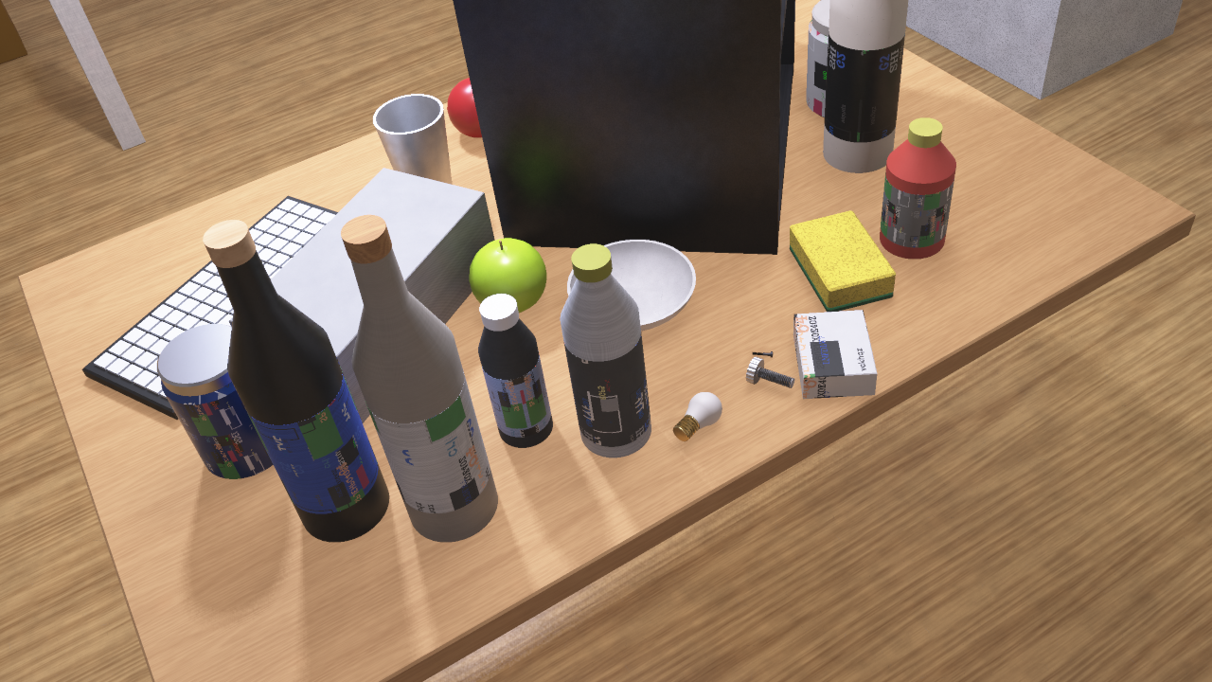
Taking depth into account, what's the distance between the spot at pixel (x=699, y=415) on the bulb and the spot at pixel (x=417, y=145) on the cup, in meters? 0.441 m.
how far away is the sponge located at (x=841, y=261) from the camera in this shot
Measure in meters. 1.053 m.
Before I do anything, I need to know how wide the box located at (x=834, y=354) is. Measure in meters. 0.065 m.
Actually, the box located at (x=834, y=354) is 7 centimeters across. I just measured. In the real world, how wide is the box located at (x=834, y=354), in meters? 0.07 m.
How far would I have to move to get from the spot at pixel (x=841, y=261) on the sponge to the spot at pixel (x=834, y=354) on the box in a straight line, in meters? 0.13 m.
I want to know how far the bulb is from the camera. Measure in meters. 1.013 m.
